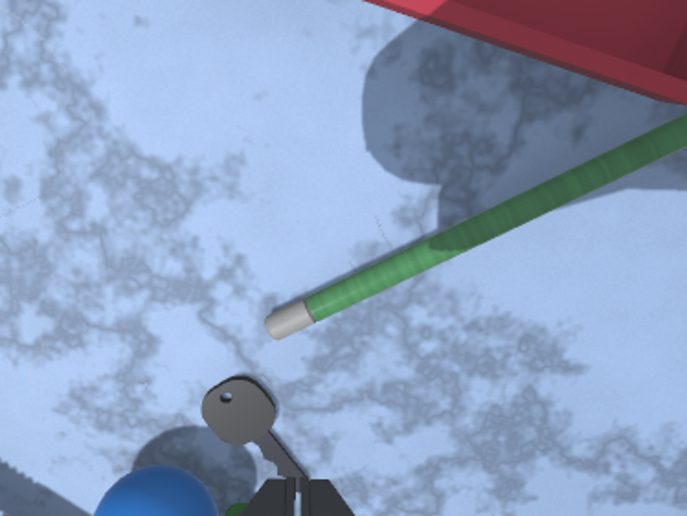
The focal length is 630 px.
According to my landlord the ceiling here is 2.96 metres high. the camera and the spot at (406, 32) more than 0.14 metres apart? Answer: yes
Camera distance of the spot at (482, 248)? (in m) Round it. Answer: 0.19 metres
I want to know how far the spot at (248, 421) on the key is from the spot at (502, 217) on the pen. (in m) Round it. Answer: 0.1 metres
